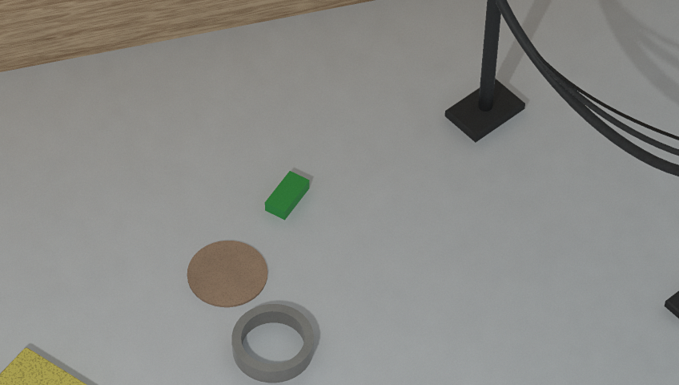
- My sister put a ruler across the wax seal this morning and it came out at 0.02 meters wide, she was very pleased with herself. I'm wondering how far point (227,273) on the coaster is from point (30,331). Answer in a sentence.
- The vector from point (227,273) on the coaster to point (30,331) has a length of 0.25 meters.
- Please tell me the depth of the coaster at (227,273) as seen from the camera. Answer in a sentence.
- Relative to the camera, the coaster at (227,273) sits at a depth of 2.75 meters.
